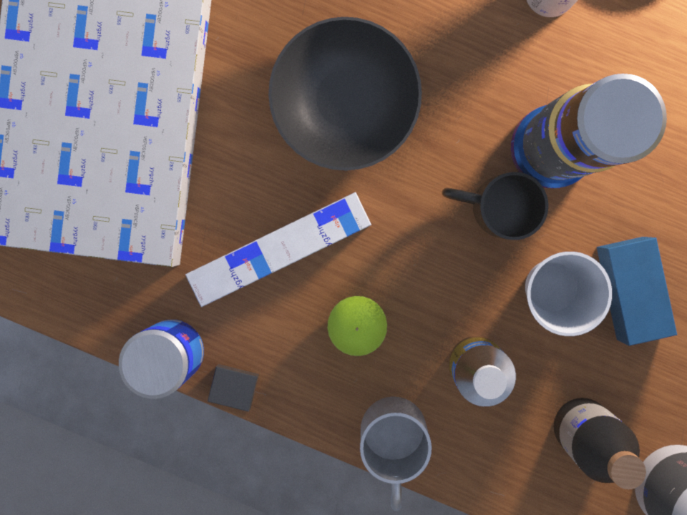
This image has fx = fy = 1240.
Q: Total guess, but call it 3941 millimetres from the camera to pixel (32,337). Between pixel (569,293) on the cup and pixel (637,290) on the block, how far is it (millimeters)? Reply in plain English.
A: The 3D distance between pixel (637,290) on the block and pixel (569,293) on the cup comes to 83 millimetres.
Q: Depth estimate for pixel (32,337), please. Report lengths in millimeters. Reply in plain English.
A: The depth at pixel (32,337) is 2244 millimetres.
